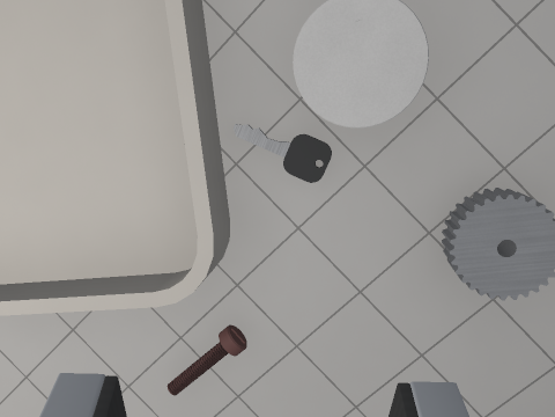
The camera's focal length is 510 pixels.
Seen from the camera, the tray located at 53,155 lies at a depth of 27 centimeters.
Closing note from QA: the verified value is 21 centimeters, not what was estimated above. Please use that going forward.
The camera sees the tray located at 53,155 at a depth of 21 centimeters.
